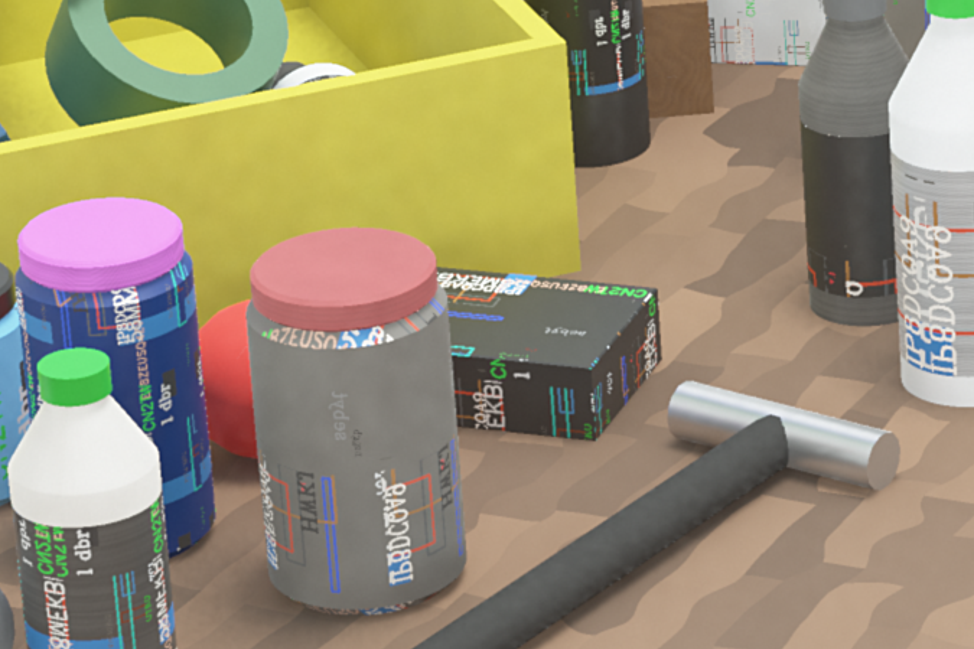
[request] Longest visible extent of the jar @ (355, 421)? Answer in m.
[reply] ~0.17 m
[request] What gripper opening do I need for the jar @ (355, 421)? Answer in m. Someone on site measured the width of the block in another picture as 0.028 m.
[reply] ~0.09 m
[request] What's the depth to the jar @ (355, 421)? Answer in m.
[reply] ~2.72 m
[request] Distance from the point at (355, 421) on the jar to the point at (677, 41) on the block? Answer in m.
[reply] ~0.57 m
